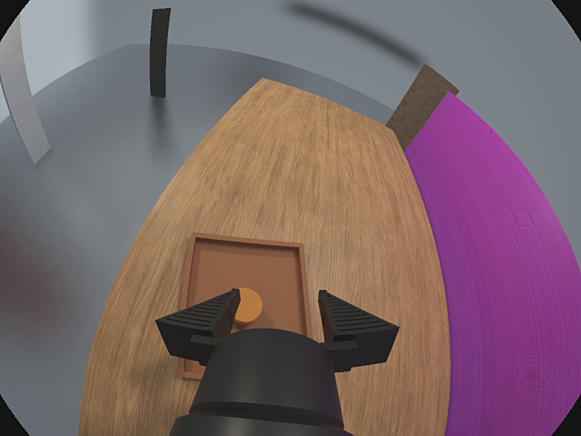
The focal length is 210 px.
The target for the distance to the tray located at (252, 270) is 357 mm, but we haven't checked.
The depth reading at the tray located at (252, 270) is 288 mm.
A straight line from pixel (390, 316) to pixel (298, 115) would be 589 mm long.
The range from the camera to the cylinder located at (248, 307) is 234 mm.
